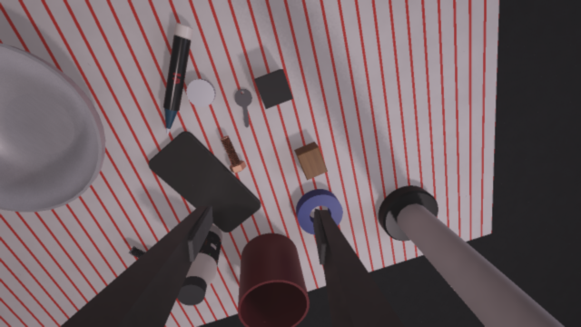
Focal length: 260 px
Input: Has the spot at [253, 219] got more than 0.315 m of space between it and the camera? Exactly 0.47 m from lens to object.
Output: yes
